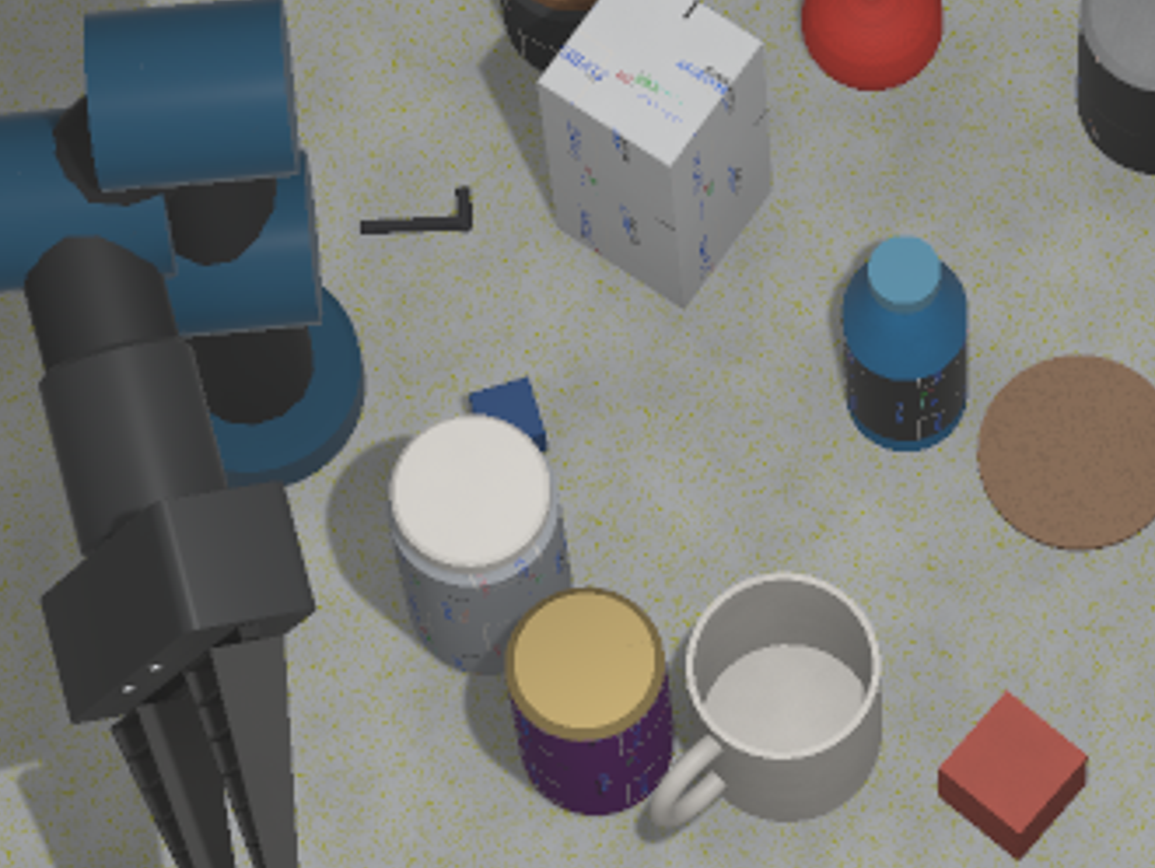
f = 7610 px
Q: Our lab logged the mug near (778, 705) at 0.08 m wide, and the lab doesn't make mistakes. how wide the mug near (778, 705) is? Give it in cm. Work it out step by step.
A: Actual size ≈ 8.0 cm, as given
There's nothing to calculate: the width is 8.0 cm.
